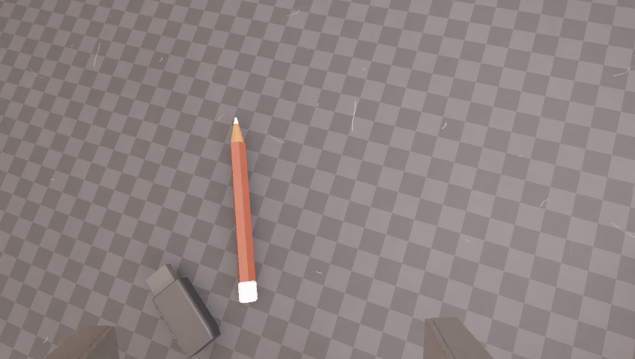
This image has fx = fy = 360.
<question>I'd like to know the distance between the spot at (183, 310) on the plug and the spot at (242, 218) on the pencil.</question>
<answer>2.5 inches</answer>
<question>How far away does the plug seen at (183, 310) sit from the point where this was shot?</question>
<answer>8.4 inches</answer>
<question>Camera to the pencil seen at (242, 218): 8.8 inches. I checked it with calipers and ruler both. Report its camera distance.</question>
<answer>8.8 inches</answer>
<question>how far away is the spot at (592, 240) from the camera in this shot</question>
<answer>7.8 inches</answer>
